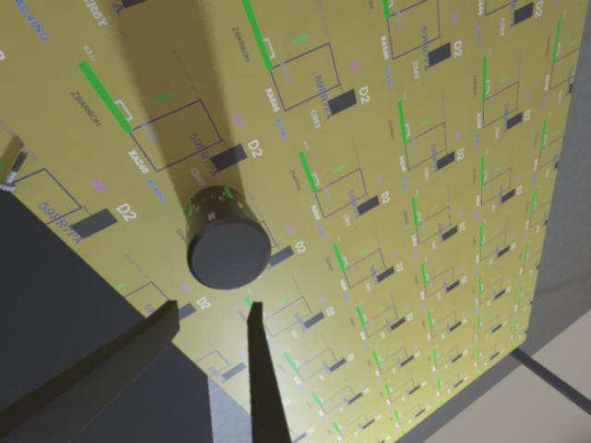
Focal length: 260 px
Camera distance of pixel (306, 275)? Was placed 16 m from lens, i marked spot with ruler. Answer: I think there's been a mix-up: it looks like 16.2 in, not 16 m.
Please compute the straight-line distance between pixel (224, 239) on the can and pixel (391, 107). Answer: roughly 11.4 in
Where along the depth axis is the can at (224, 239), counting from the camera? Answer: Its depth is about 8.5 in.
